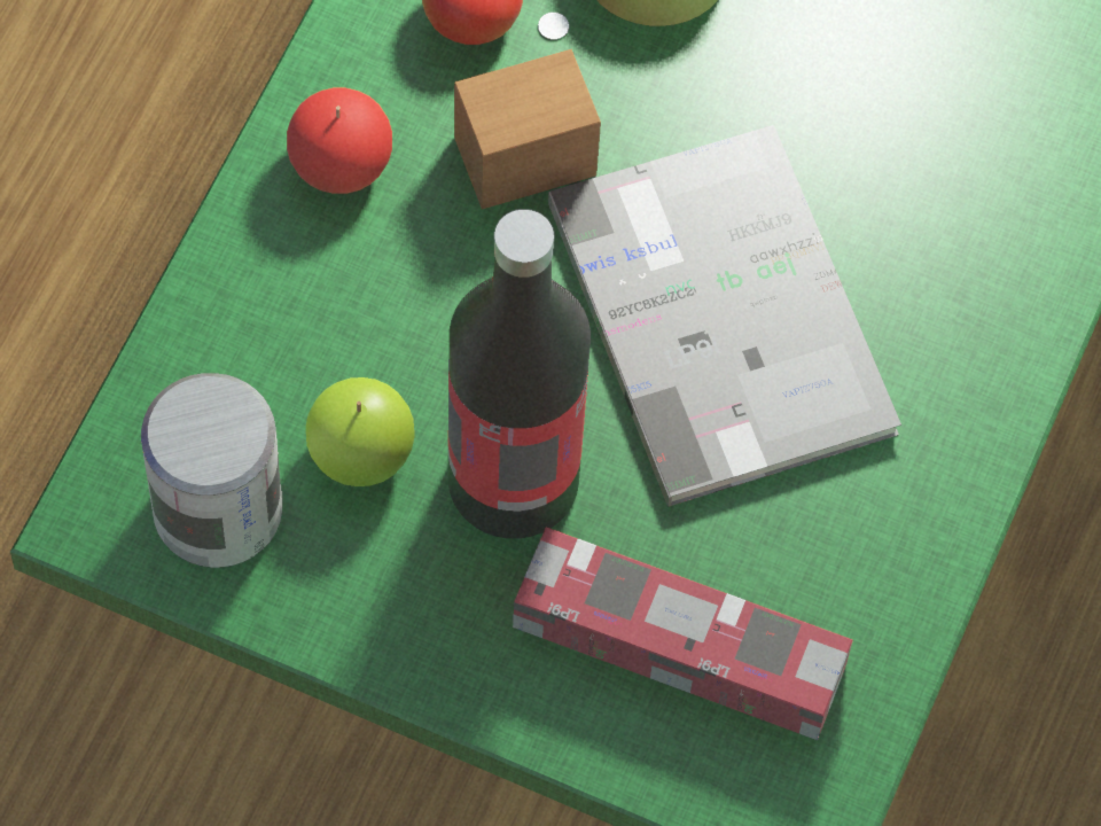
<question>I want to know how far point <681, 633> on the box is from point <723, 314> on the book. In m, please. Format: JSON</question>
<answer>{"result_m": 0.21}</answer>
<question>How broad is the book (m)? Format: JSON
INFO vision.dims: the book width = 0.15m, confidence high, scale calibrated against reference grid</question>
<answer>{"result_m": 0.15}</answer>
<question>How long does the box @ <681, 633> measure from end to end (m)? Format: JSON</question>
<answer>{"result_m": 0.19}</answer>
